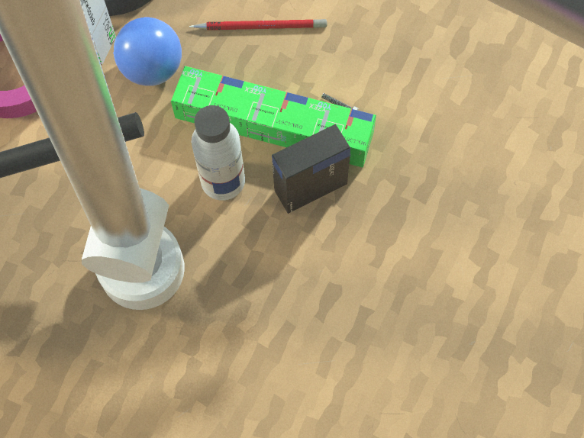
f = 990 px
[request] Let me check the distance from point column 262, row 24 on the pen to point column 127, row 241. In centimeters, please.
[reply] 32.9
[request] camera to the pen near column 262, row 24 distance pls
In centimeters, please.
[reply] 102.1
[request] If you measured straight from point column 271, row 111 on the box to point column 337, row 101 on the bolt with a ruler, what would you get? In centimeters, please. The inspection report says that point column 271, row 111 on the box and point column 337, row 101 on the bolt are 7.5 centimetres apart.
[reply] 7.5
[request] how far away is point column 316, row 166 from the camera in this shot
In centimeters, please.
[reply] 87.9
